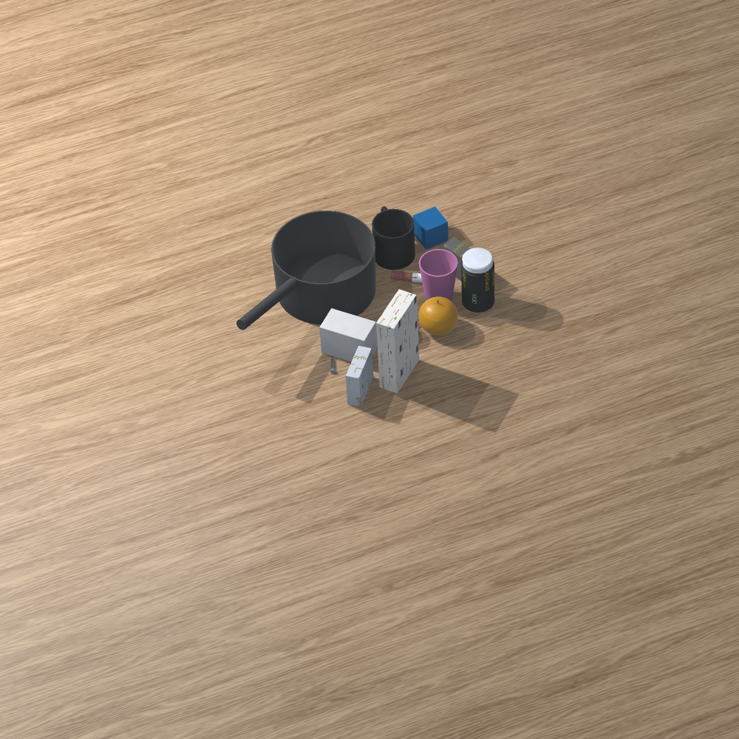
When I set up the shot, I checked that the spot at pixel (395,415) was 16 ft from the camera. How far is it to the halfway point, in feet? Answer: 8 ft.
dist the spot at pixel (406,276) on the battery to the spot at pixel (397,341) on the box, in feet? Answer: 1 ft.
